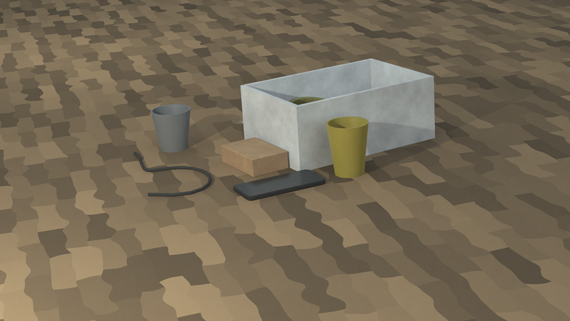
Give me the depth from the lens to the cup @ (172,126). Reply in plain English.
Looks like 2.08 meters.
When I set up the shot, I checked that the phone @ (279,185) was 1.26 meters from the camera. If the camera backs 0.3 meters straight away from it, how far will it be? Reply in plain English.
It works out to 1.56 meters.
